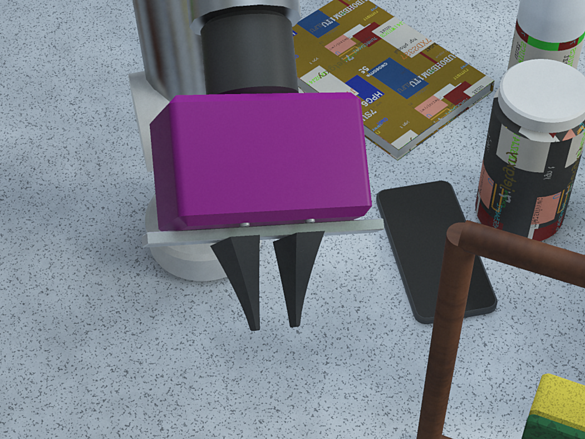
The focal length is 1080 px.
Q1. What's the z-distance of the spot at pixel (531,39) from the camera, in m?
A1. 0.928

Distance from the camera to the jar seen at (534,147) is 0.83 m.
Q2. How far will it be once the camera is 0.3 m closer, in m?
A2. 0.53

